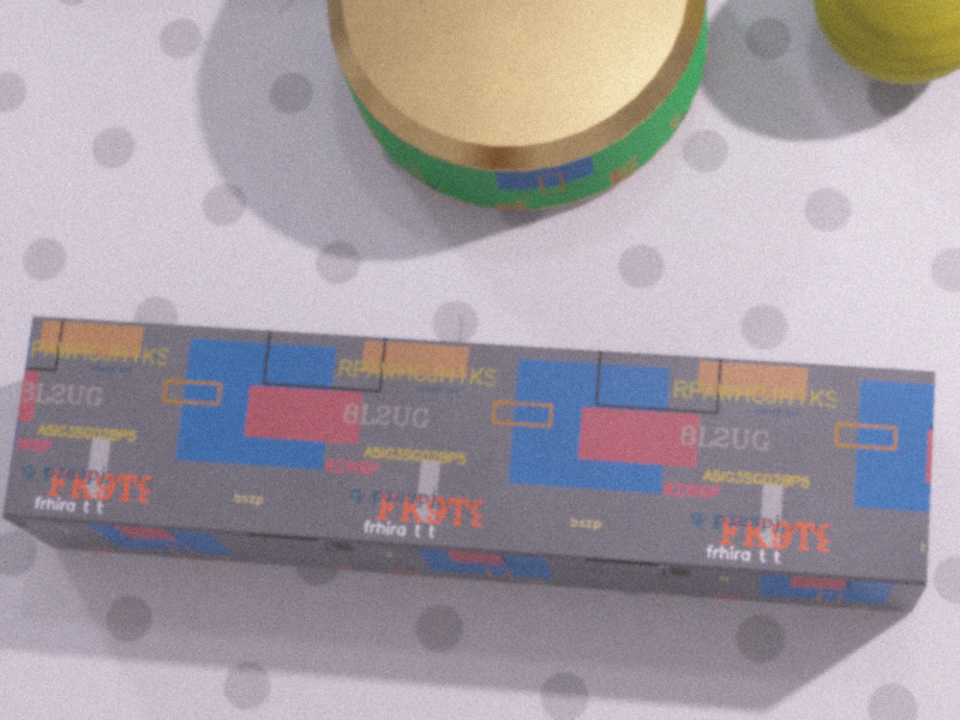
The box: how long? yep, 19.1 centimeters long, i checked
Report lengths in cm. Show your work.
Actual size: about 19.1 cm (given)
Answer: 19.1 cm
